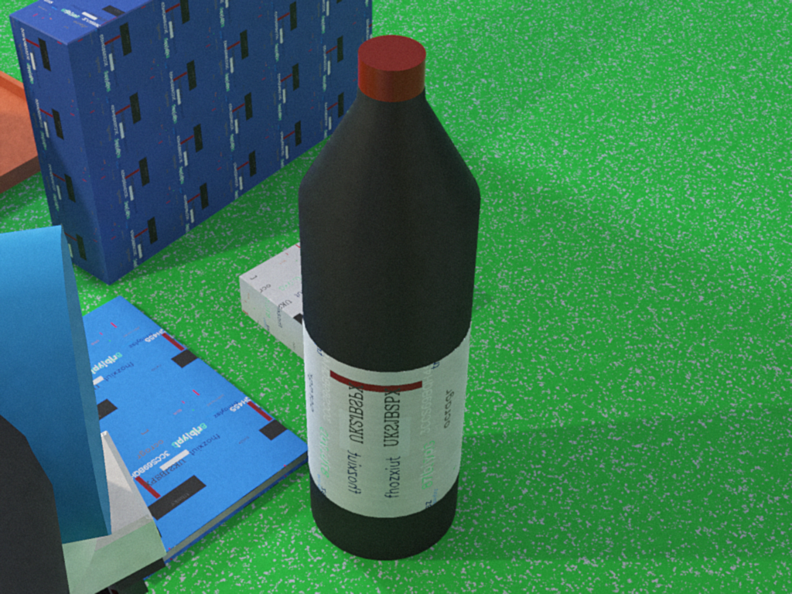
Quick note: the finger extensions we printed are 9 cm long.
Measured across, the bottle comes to 9 cm.
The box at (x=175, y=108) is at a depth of 89 cm.
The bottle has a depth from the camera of 61 cm.
